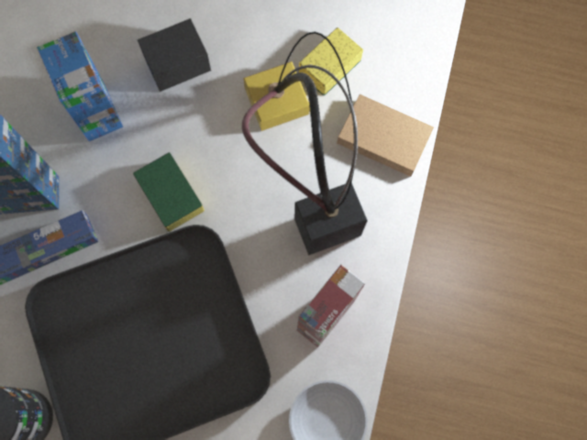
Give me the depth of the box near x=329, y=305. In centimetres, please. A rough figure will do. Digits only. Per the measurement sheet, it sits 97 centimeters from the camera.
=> 97
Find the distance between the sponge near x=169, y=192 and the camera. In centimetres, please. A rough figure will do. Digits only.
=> 115
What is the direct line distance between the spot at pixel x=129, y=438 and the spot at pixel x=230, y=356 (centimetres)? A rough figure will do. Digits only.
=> 19
